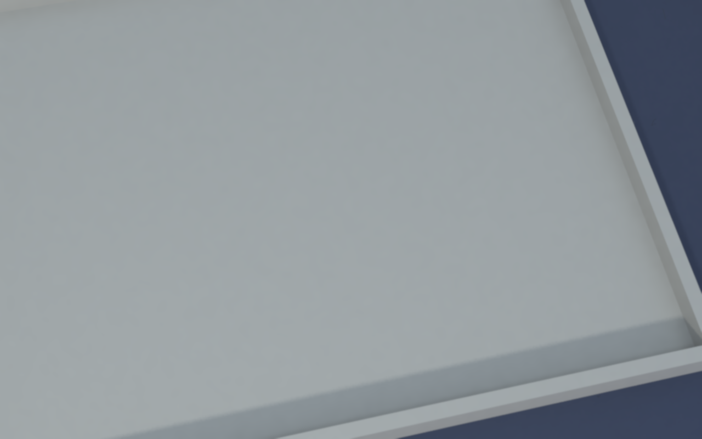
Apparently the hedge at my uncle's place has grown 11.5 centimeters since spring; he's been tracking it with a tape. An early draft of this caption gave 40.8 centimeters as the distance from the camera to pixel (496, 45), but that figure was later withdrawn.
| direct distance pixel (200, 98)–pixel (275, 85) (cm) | 2.7 |
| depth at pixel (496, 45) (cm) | 41.1 |
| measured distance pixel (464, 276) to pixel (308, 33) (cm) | 10.8 |
